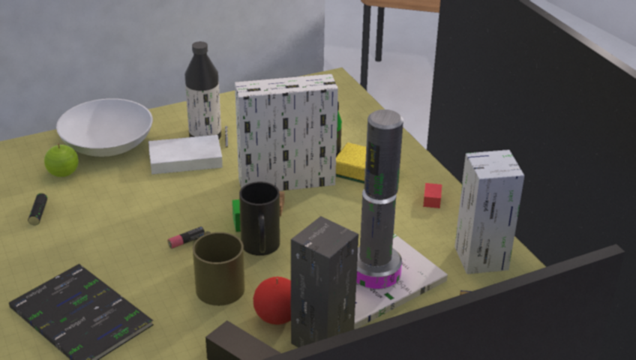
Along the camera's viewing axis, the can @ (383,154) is 1.45 metres out.
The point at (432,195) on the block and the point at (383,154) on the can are 0.36 metres apart.
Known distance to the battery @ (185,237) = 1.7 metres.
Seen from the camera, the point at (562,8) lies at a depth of 4.63 metres.
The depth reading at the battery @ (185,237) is 1.7 metres.
